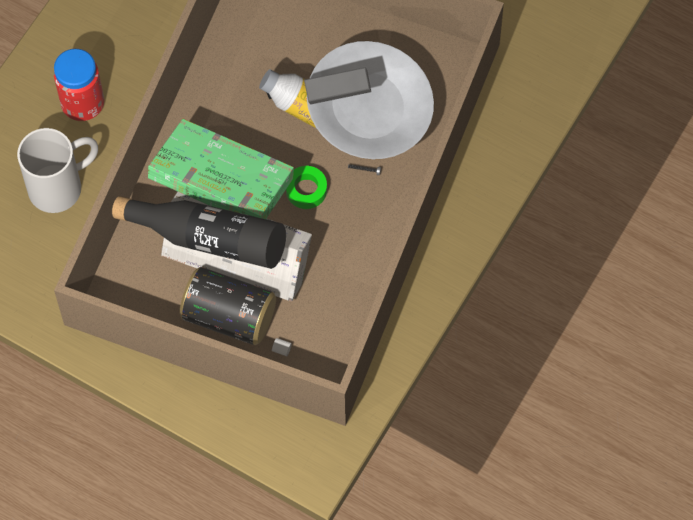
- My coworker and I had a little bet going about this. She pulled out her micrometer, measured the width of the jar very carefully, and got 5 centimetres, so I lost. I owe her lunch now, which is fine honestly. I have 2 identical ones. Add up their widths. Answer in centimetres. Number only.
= 10
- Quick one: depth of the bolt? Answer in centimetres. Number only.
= 299
